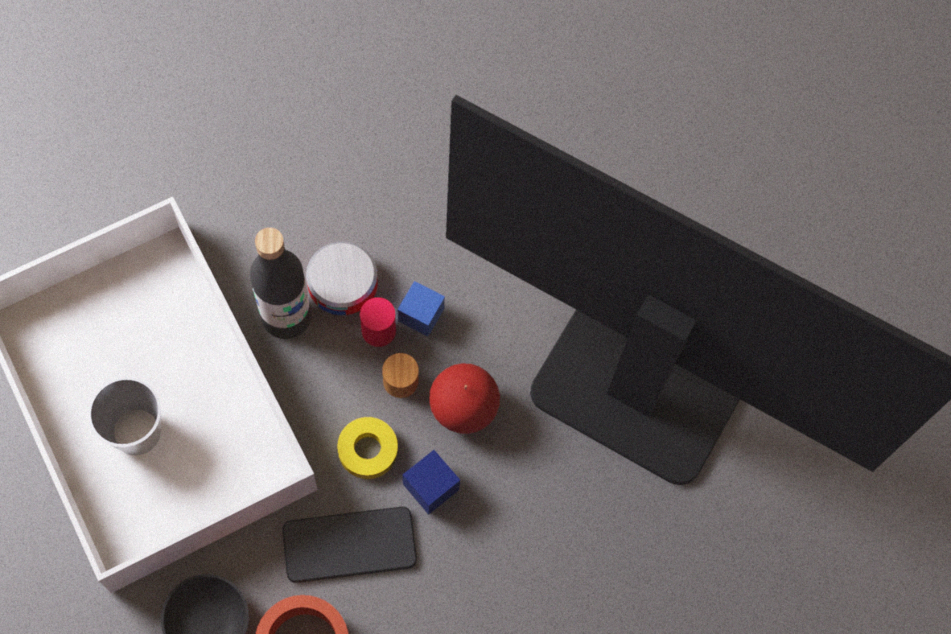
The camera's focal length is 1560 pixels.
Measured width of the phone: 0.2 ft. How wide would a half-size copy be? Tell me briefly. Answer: That comes to 0.1 ft.
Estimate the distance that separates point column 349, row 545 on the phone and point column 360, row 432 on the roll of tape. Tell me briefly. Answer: Straight line: 0.4 ft.
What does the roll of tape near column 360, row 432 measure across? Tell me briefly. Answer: 0.2 ft
